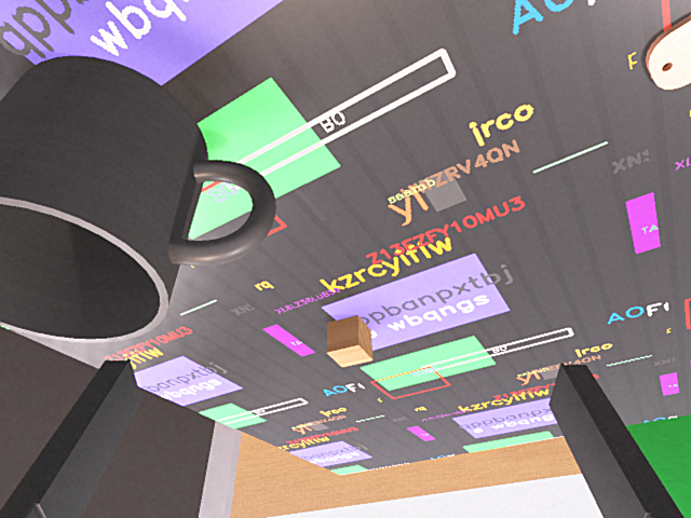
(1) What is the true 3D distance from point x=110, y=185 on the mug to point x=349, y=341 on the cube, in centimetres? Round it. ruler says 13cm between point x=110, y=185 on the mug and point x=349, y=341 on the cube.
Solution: 13cm
